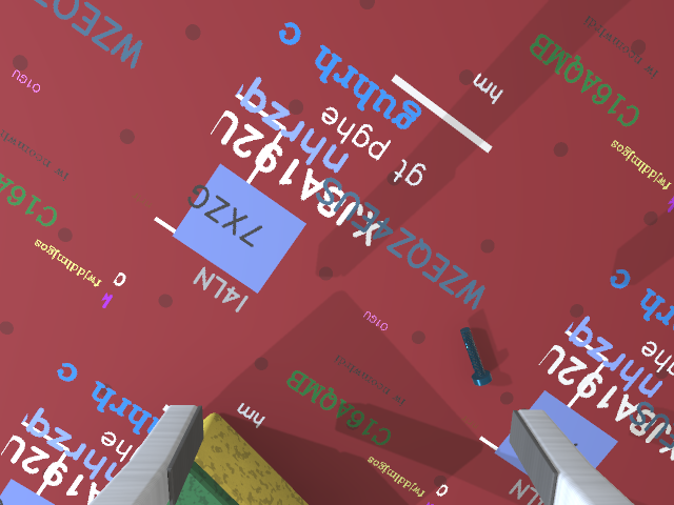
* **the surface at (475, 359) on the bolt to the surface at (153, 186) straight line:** 5.6 inches
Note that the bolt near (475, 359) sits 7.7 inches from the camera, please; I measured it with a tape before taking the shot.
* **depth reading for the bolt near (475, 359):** 7.7 inches
